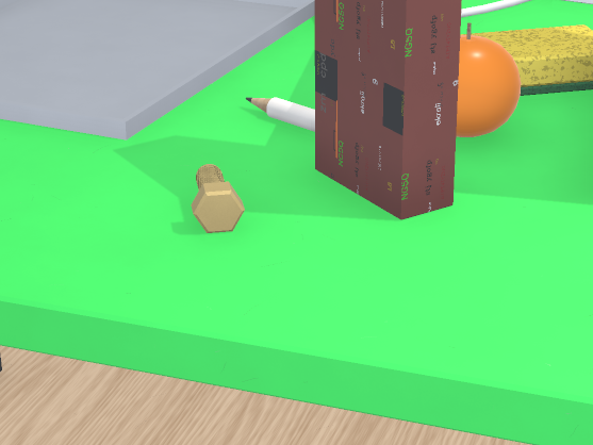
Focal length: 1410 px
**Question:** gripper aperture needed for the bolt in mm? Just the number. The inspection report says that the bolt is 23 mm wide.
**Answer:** 23

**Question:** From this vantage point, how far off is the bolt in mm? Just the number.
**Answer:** 706

